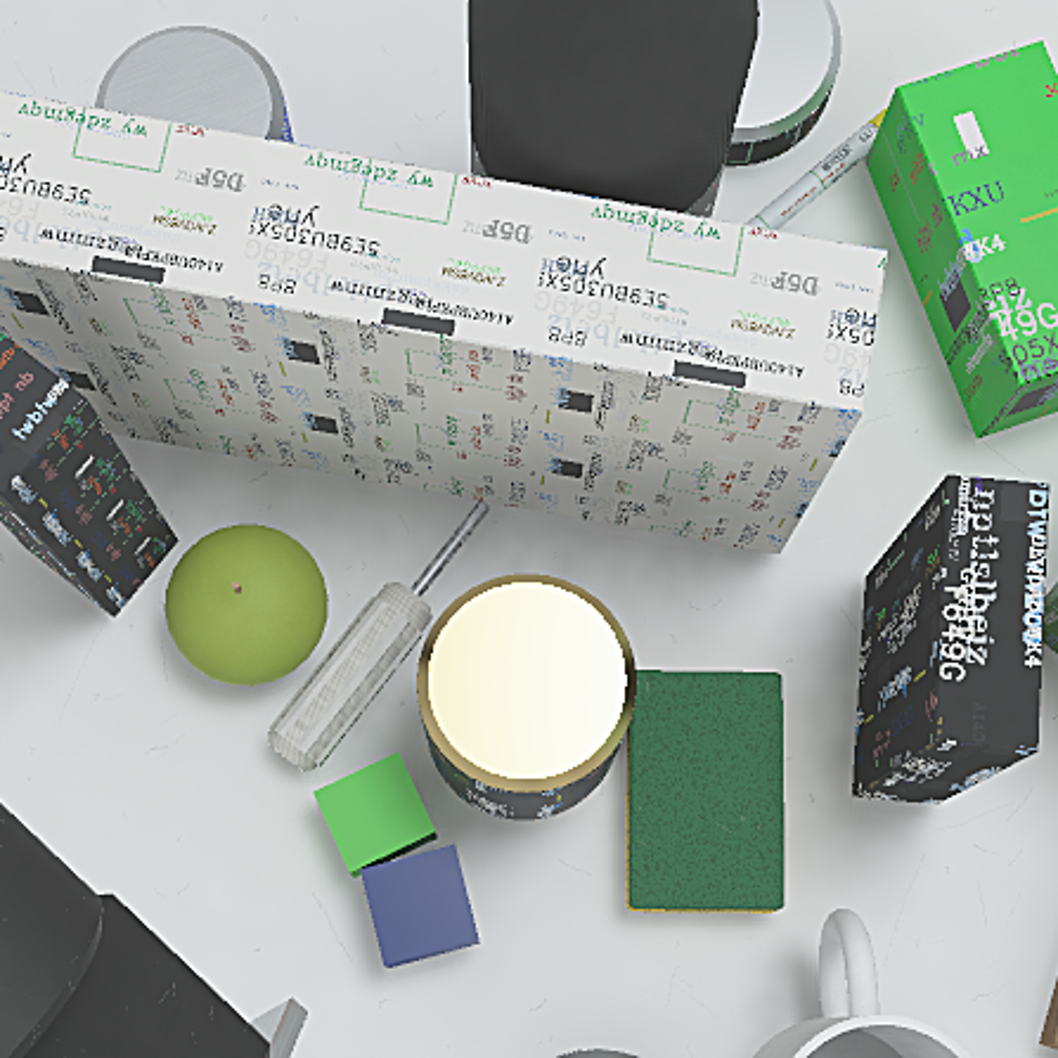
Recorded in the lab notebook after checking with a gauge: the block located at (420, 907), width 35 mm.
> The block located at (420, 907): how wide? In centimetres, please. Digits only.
3.5
